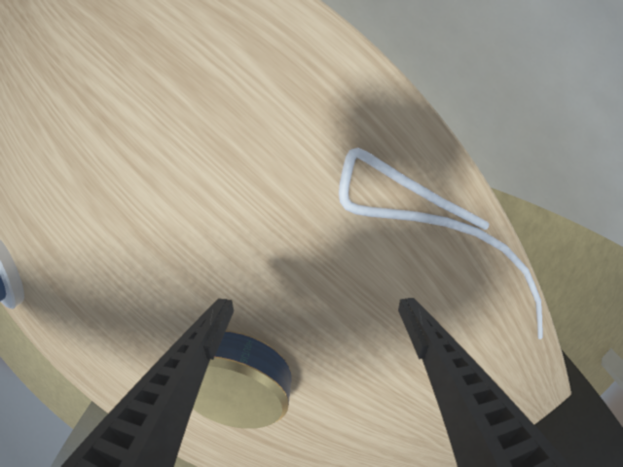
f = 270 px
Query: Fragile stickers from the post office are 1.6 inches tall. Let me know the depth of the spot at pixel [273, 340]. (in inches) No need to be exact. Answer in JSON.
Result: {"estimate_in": 7}
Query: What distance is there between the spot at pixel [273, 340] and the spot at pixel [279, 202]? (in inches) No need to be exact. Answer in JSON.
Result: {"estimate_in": 4}
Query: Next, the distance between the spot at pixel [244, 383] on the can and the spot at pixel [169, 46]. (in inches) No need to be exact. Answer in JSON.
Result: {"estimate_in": 8}
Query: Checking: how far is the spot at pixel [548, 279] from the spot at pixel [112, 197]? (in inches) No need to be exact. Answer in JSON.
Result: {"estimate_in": 61}
